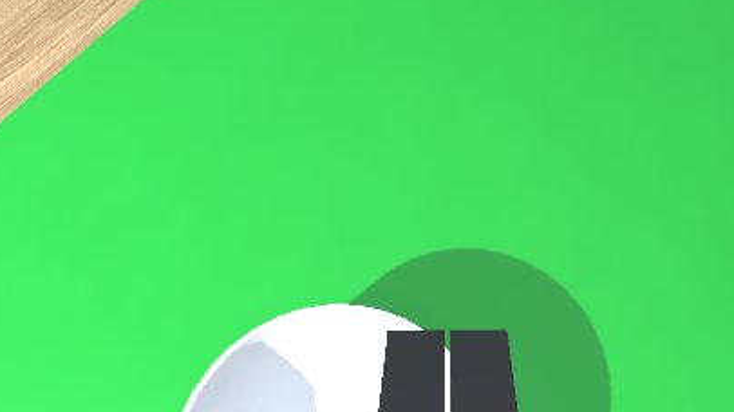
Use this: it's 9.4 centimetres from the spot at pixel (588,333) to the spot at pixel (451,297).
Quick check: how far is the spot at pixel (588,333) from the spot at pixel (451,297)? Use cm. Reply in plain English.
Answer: From the spot at pixel (588,333) to the spot at pixel (451,297) it is 9.4 centimetres.
